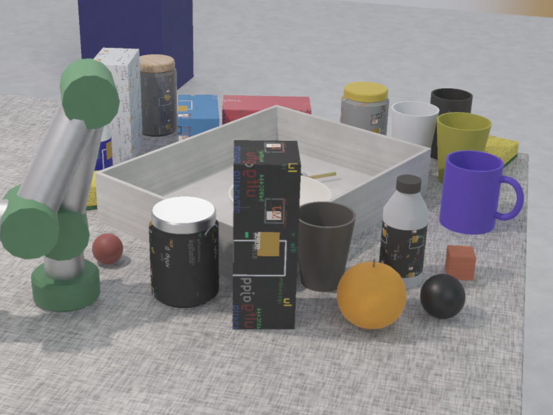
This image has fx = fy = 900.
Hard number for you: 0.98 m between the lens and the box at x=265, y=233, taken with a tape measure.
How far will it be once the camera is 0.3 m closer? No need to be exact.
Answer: It works out to 0.68 m.
